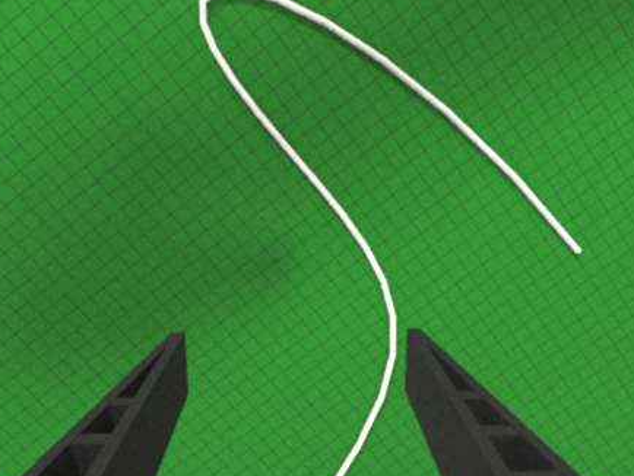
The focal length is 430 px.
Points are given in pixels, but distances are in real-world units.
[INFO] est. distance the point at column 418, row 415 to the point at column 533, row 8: 19.7 centimetres
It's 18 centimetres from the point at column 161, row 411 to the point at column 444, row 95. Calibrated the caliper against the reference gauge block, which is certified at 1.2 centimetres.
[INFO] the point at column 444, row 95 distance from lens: 20.3 centimetres
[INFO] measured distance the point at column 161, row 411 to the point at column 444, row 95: 18 centimetres
